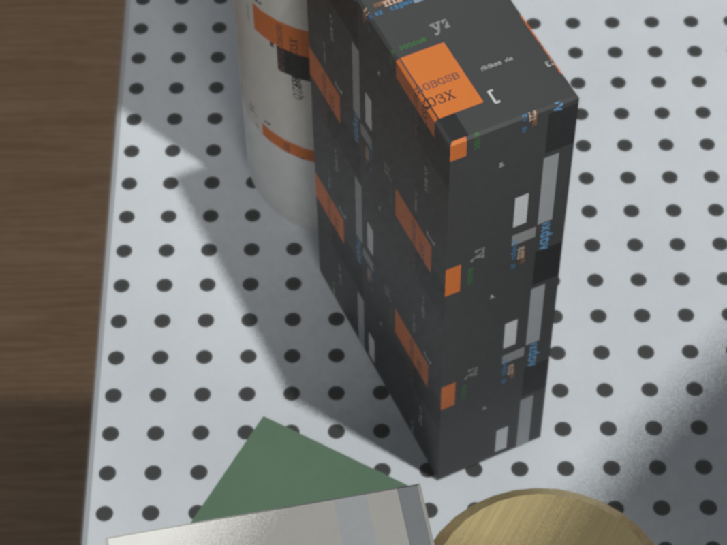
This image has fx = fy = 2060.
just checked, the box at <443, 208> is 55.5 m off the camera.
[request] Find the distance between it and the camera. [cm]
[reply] About 55.5cm, going by the photo. Is 55.5 m a typo?
